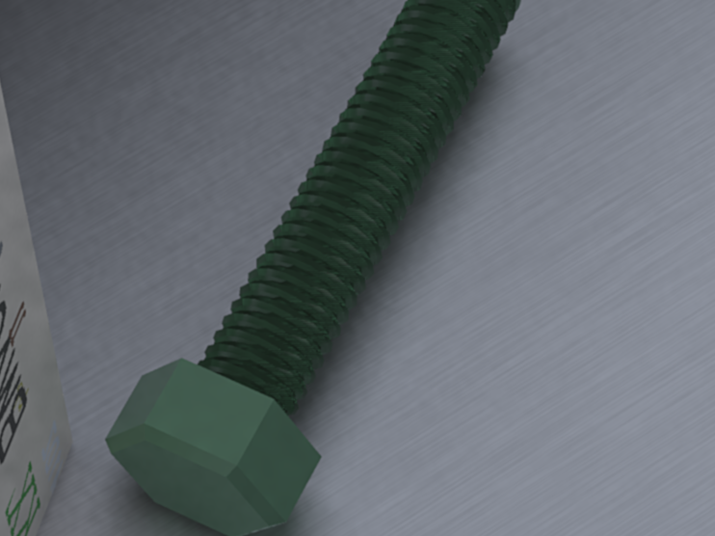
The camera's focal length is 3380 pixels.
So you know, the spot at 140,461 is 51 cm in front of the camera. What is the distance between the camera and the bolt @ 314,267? 52 cm
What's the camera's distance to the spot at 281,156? 55.2 cm
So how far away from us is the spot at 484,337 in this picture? 53.7 cm
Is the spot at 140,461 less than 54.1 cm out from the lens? yep
